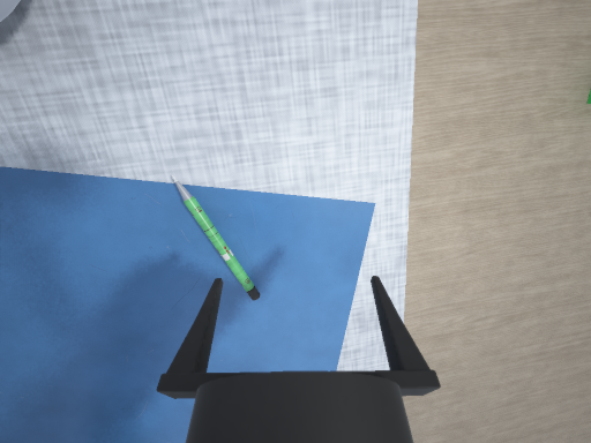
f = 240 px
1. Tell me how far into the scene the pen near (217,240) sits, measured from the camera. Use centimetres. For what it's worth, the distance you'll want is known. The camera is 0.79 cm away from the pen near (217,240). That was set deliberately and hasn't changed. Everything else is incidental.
About 18.9 cm, going by the photo. Is 0.79 cm a typo?
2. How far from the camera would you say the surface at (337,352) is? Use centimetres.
Around 25.5 cm
